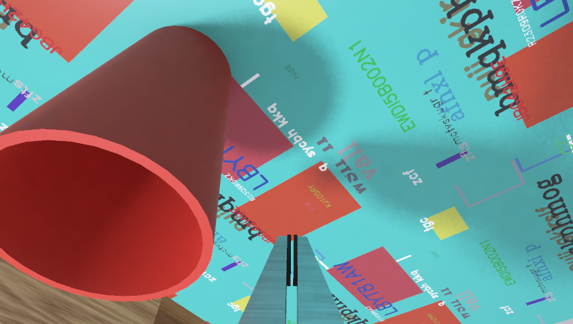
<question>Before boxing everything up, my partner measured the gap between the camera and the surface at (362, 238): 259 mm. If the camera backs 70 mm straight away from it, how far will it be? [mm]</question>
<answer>329 mm</answer>
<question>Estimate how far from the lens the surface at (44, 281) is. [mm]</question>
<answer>~122 mm</answer>
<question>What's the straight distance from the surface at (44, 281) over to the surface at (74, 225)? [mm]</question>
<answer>~20 mm</answer>
